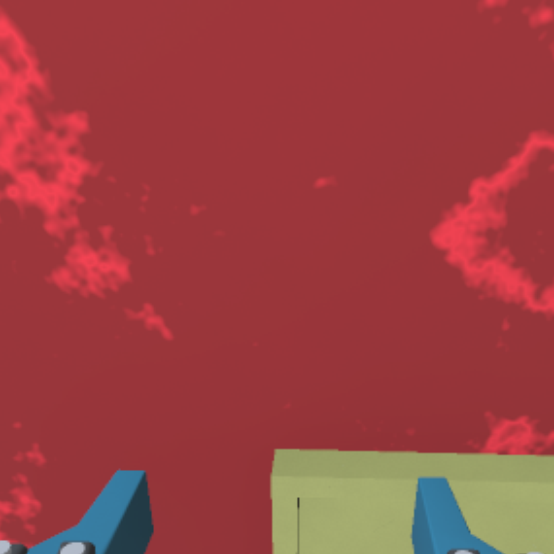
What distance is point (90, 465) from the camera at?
16.3 cm

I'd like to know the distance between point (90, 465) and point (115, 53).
11 cm

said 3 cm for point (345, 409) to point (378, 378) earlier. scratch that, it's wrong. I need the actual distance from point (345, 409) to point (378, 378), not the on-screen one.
1.3 cm

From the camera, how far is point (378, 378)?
14.5 cm

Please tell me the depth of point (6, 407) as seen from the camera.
15.9 cm

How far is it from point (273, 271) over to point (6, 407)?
8.6 cm

